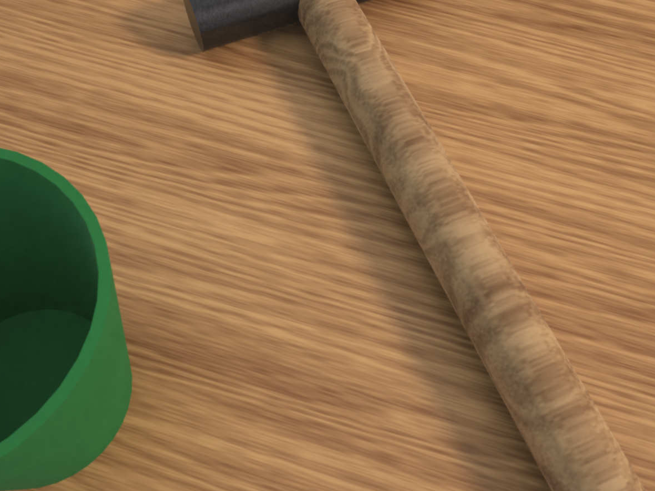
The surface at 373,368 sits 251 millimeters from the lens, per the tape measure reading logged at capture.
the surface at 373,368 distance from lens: 251 millimeters
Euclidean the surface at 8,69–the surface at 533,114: 224 millimeters
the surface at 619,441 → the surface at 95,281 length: 178 millimeters
